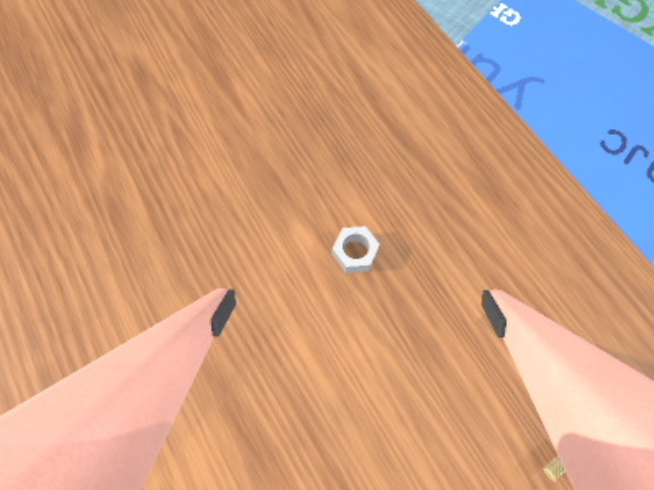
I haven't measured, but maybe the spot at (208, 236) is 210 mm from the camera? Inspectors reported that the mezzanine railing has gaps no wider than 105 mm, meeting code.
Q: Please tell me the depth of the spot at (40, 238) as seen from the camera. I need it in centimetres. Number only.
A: 21.5
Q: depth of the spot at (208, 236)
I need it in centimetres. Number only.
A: 21.5
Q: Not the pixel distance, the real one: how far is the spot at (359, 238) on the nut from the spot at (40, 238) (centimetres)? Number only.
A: 15
